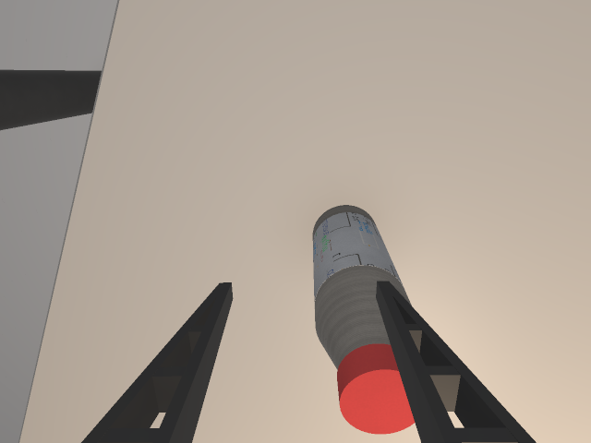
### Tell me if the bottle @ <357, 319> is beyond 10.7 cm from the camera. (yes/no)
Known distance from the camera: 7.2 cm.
No.

